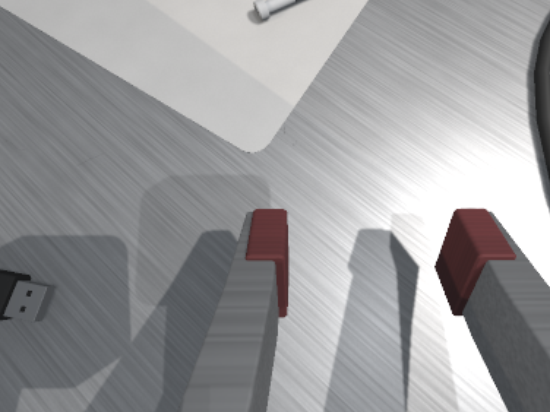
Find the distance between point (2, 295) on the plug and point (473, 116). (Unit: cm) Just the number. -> 19.3
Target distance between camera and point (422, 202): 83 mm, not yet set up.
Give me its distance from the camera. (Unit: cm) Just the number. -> 13.1
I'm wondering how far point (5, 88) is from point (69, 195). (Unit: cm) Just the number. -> 6.7
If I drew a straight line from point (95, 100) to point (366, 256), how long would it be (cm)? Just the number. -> 13.8
